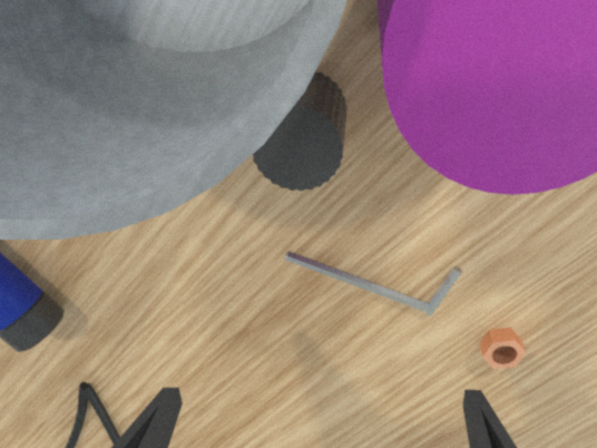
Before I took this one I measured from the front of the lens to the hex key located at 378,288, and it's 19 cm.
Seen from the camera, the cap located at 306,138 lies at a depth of 13.5 cm.
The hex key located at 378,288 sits 19 cm from the camera.
